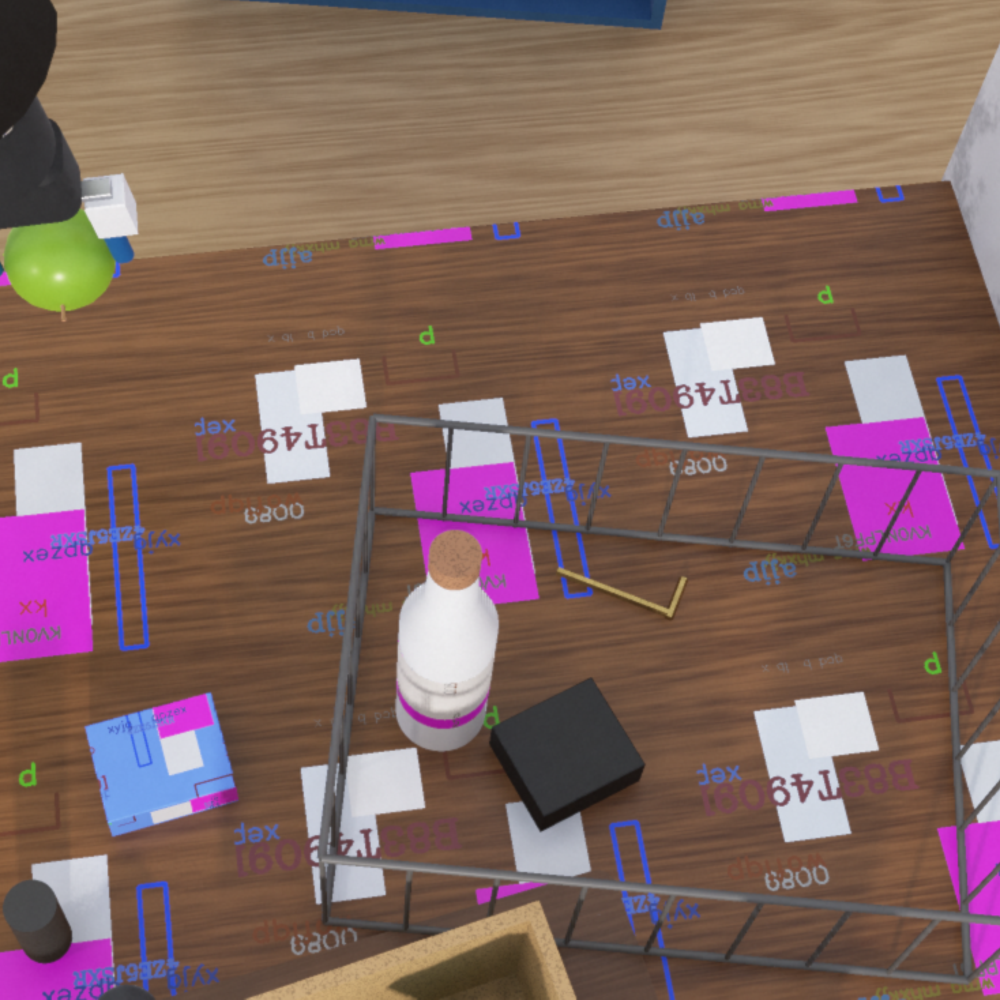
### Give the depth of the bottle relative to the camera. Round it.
I'd estimate 113 cm.

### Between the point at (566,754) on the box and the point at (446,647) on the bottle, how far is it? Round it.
Approximately 15 cm.

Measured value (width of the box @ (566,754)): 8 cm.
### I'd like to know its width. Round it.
You said it's 8 cm.

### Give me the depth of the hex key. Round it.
The depth is 130 cm.

